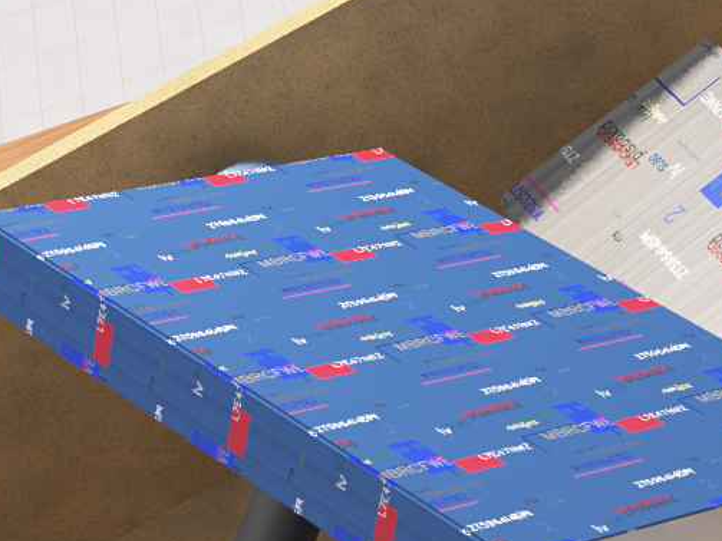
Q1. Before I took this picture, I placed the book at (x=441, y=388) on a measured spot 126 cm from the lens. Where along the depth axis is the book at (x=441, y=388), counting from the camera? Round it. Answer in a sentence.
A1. The scene depth at the book at (x=441, y=388) is 126 cm.

